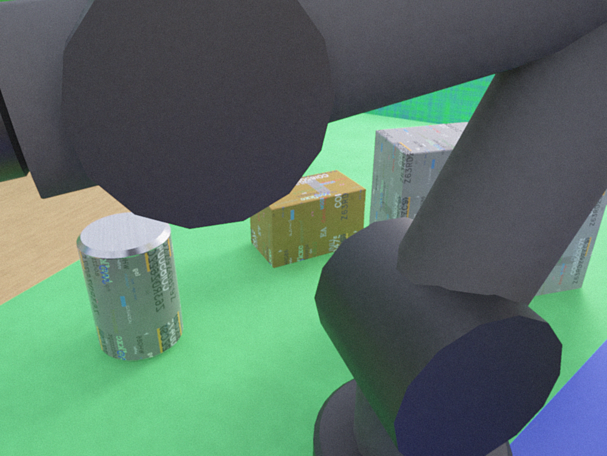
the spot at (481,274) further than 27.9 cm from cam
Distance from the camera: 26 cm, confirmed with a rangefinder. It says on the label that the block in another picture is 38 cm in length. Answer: nope
